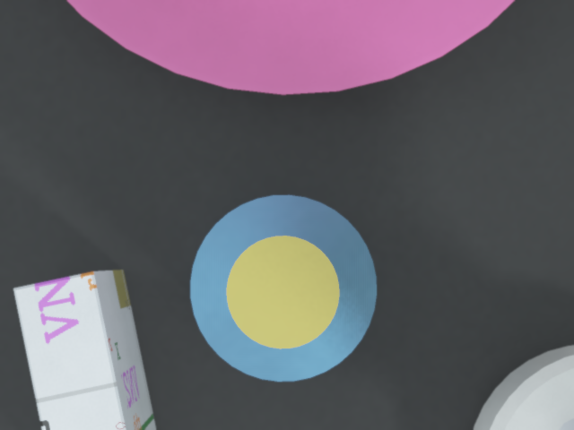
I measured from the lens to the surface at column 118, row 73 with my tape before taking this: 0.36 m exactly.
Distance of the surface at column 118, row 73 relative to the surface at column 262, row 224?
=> 0.12 m.
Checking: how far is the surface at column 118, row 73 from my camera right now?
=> 0.36 m.
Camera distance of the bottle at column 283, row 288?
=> 0.24 m.
